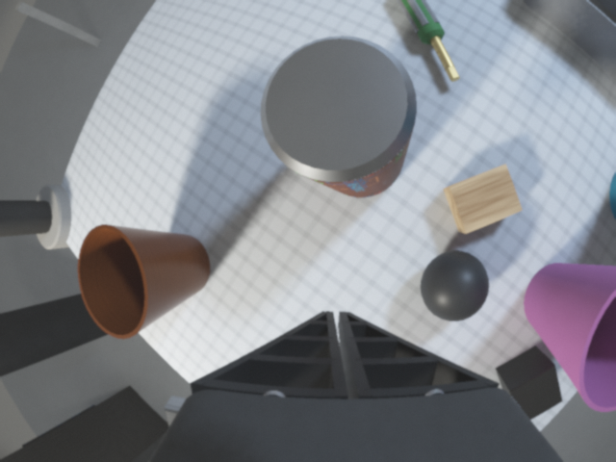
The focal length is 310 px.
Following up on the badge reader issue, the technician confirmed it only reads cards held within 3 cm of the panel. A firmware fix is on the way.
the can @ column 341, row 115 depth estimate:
11 cm
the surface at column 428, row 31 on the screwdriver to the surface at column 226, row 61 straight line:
18 cm
